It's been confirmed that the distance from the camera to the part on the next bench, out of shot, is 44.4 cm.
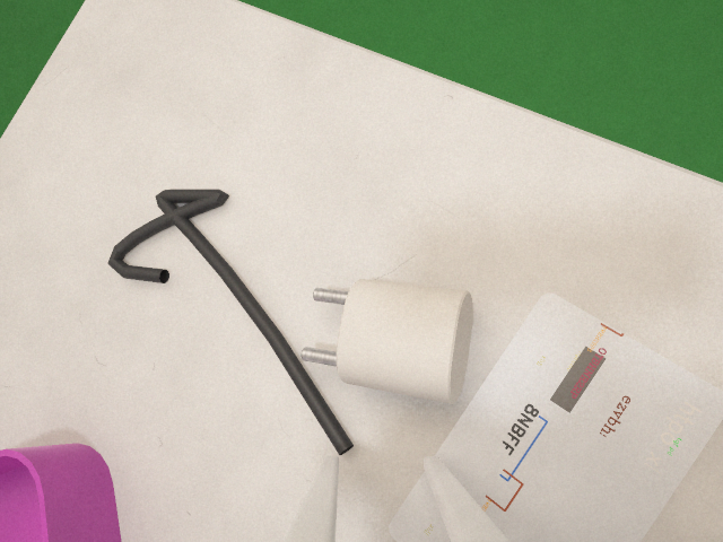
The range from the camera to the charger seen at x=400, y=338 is 14.8 cm.
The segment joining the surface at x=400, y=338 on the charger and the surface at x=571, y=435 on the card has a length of 5.4 cm.
